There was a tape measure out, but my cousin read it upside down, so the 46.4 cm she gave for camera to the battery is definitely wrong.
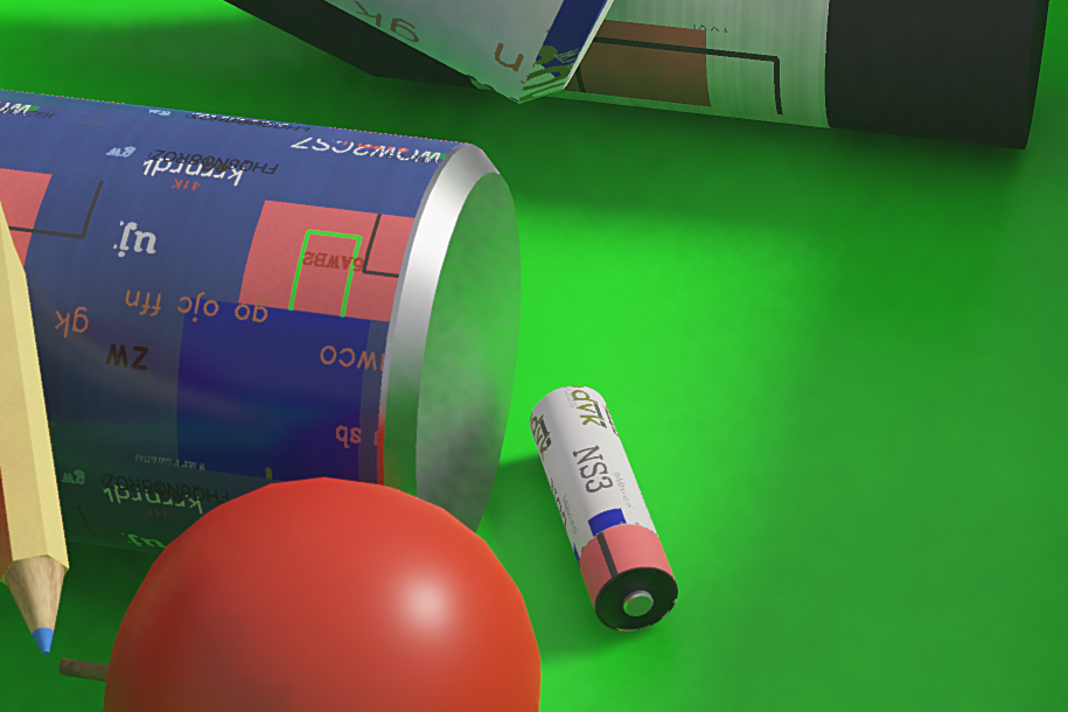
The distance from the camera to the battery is 46.1 cm.
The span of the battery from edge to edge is 1.4 cm.
